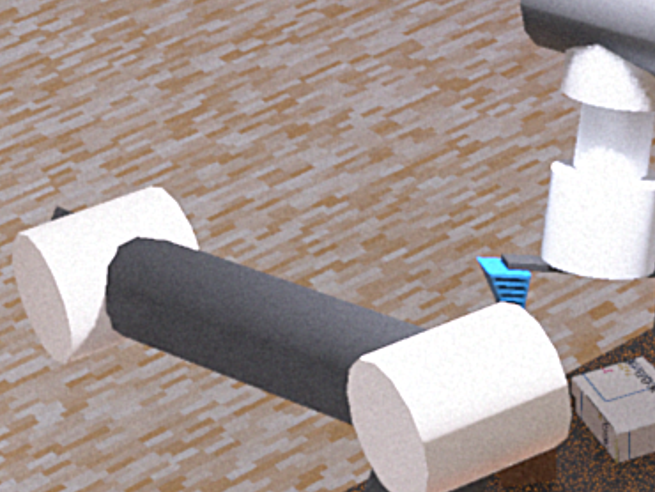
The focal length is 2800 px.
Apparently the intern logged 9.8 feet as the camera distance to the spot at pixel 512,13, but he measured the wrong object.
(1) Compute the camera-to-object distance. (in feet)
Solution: Around 14.5 feet.
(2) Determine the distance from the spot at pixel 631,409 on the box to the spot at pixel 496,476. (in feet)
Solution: They're about 0.4 feet apart.
